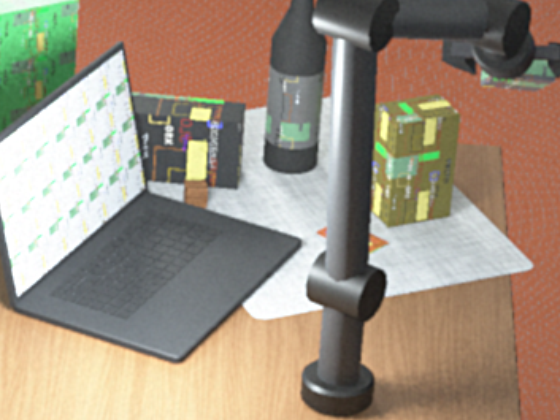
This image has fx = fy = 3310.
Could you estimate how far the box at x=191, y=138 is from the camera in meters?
4.4 metres
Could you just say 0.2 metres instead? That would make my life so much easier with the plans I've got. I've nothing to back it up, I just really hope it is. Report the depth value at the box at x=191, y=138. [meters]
4.4 metres
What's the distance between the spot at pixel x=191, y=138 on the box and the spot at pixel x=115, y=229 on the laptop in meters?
0.2 metres
